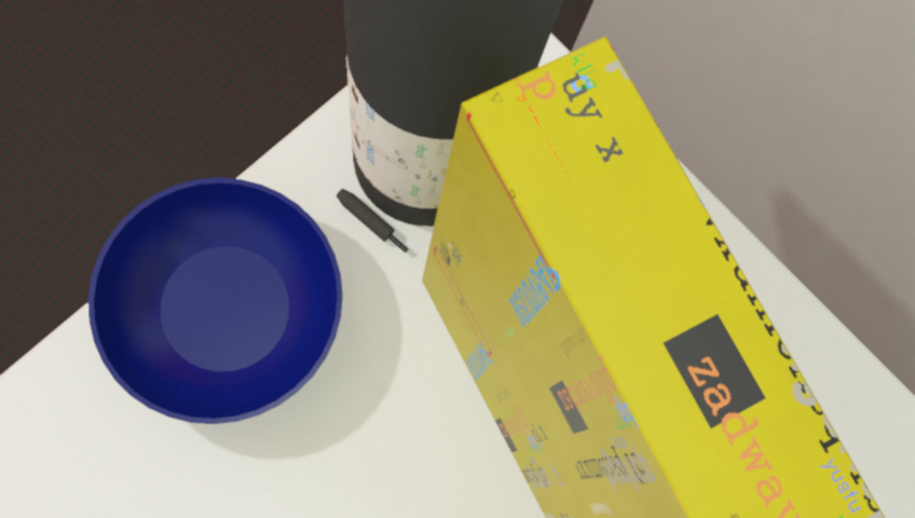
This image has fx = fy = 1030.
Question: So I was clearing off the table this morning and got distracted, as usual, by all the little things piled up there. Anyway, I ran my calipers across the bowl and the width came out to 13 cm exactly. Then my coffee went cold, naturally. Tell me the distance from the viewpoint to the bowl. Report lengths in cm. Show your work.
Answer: True span ~ 13.0 cm (given)
Opposite edges: (89, 301), (341, 301)
Apparent span = 341 - 89 = 252 px
Depth = focal length * true span / apparent span = 1030 * 13.0 / 252 = 53.1 cm
